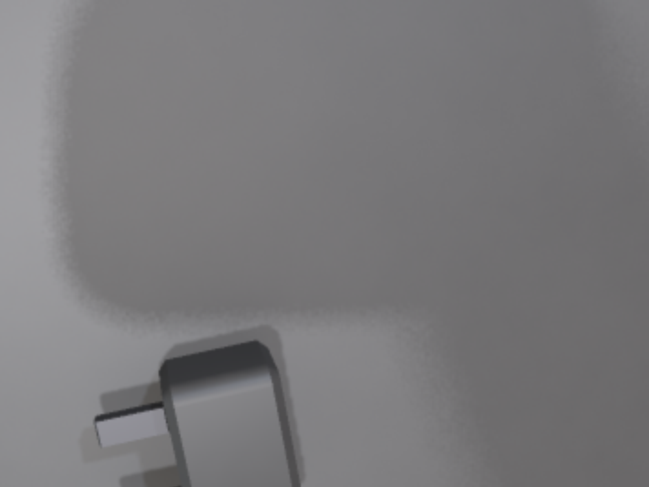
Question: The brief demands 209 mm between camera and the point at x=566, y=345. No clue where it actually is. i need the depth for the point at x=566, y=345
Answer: 268 mm

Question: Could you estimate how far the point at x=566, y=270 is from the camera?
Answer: 263 mm

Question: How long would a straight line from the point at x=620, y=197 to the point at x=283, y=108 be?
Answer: 85 mm

